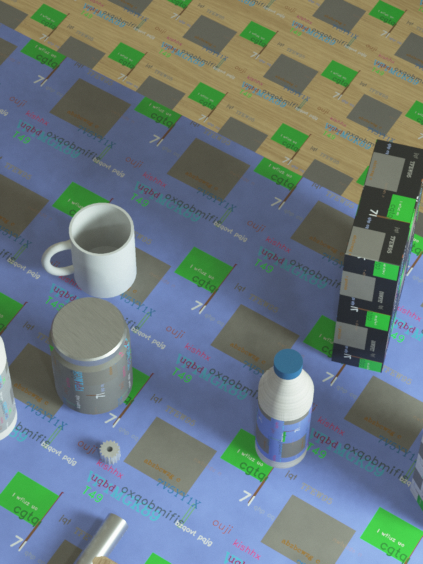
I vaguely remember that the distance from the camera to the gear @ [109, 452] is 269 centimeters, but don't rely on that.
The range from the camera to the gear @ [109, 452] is 187 centimeters.
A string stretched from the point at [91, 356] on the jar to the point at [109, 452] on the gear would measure 12 centimeters.
